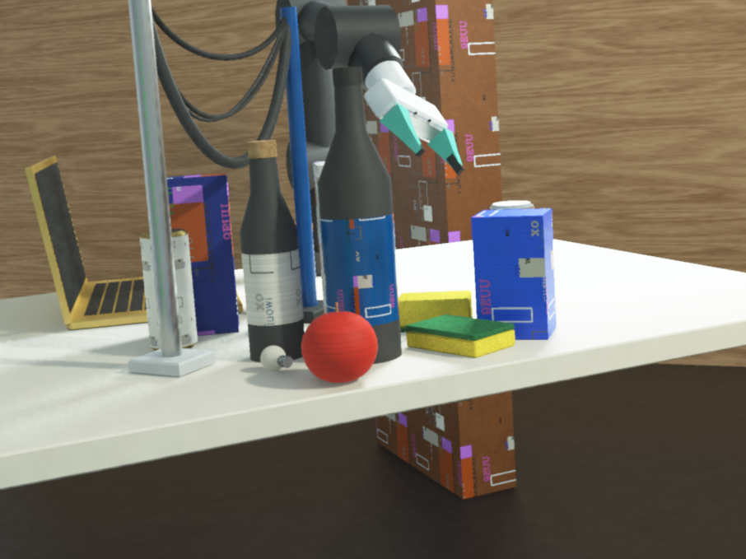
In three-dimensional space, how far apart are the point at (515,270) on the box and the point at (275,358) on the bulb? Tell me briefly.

Looks like 0.274 meters.

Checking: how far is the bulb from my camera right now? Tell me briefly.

1.101 meters, roughly.

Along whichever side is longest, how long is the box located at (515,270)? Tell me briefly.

0.14 meters.

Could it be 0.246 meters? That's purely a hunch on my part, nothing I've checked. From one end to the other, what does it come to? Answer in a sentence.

It measures roughly 0.14 meters.

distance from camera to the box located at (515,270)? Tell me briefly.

Around 1.179 meters.

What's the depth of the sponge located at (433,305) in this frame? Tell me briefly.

Roughly 1.252 meters from the viewpoint.

